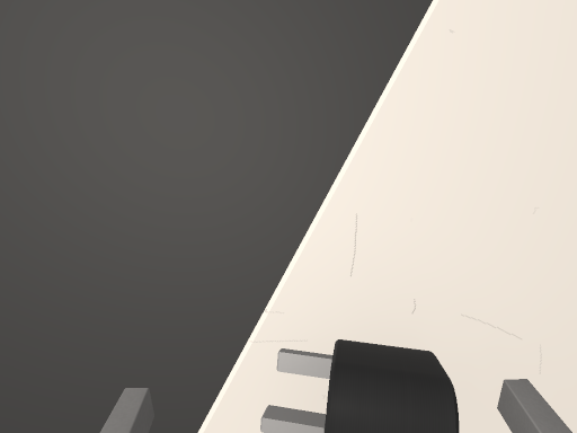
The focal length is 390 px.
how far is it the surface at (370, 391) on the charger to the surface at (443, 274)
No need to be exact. ~5 cm
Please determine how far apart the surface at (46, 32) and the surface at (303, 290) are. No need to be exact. My estimate is 118 cm.
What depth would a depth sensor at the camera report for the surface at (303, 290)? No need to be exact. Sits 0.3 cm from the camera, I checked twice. About 14 cm, going by the photo. Is 0.3 cm a typo?
